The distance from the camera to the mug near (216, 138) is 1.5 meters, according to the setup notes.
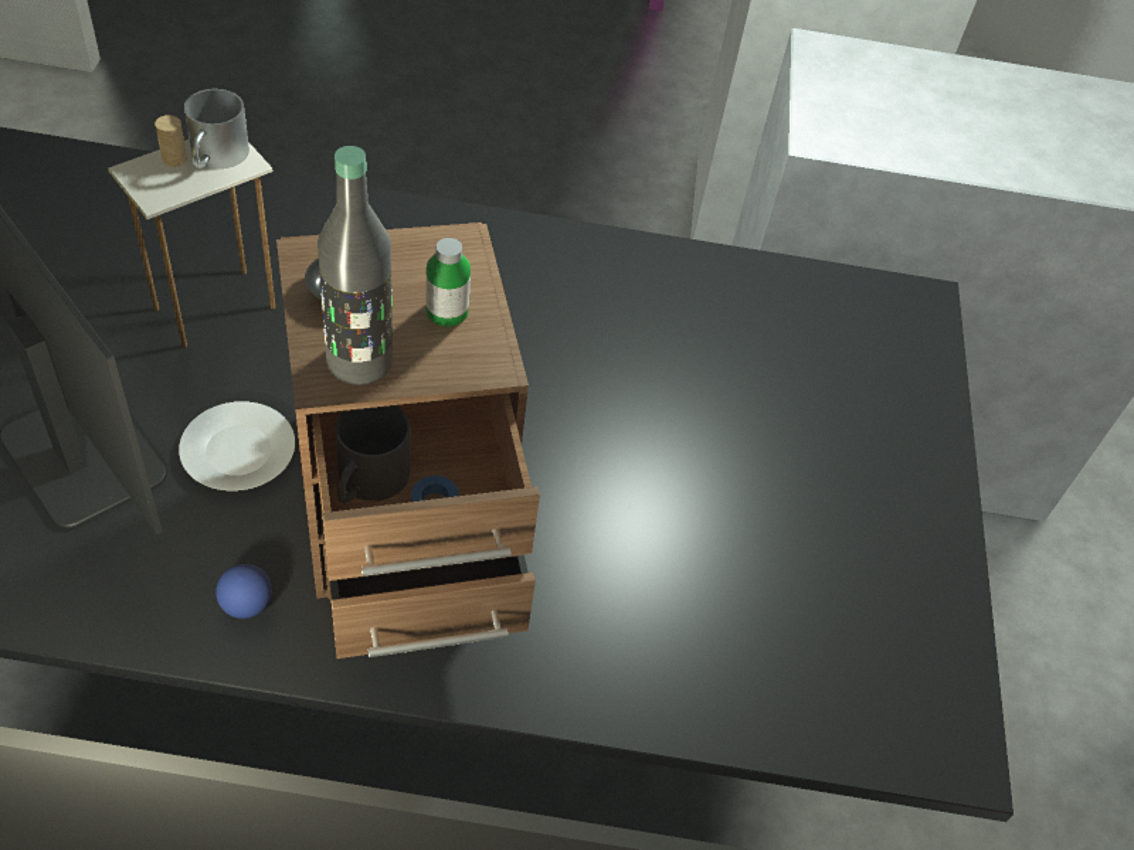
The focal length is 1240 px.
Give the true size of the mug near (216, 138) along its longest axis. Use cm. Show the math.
Depth = 150.0 cm (your figure)
Endpoints: (211, 90), (221, 167)
Apparent size = sqrt((221 - 211)^2 + (167 - 90)^2) = 78 px
True size = depth * apparent size / focal length = 150.0 * 78 / 1240 = 9.4 cm
